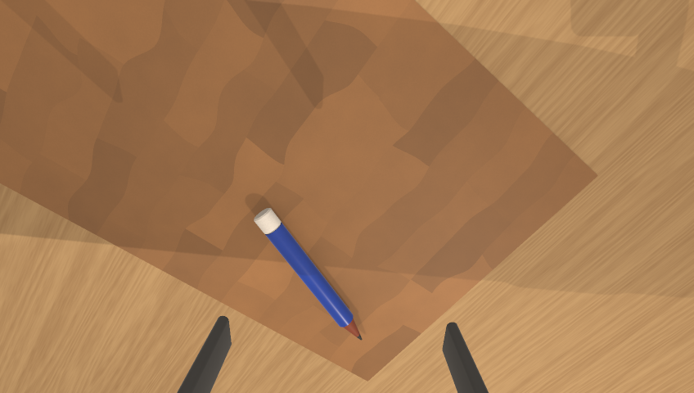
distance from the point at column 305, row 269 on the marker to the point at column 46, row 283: 22 centimetres
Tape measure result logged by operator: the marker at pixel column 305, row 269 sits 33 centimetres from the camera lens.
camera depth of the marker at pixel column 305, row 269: 33 centimetres
